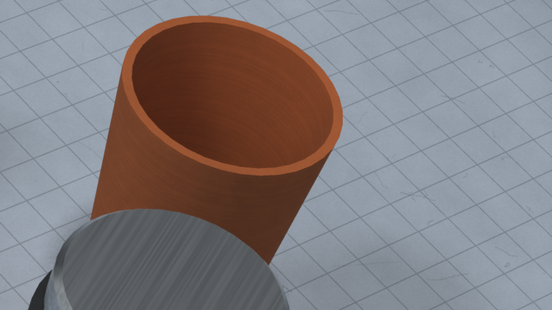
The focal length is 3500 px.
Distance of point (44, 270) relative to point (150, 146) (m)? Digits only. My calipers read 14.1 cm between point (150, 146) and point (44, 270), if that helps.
0.141

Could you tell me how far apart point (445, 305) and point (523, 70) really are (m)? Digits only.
0.161

